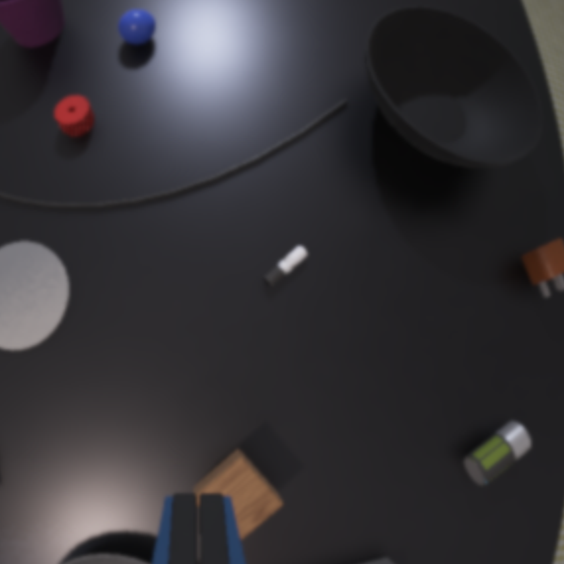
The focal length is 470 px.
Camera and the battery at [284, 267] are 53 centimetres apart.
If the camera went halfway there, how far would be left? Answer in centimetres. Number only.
26.5

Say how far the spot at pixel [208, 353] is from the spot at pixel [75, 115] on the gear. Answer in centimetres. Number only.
34.1

